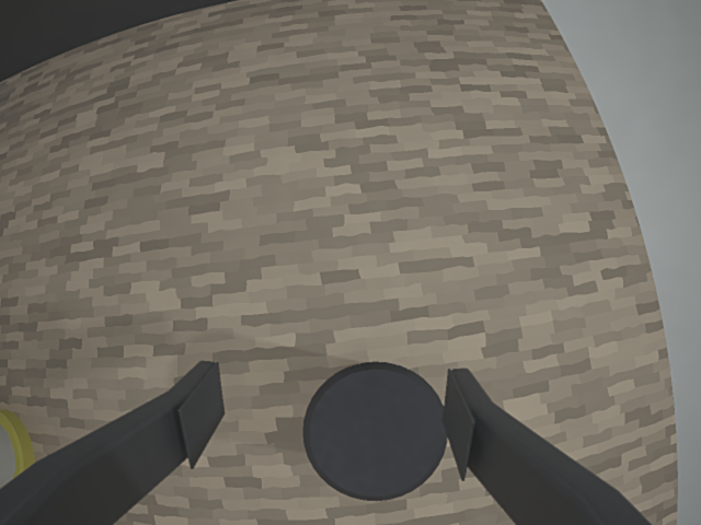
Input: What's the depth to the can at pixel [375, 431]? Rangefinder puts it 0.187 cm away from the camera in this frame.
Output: I think there's been a mix-up: it looks like 0.187 meters, not 0.187 cm.
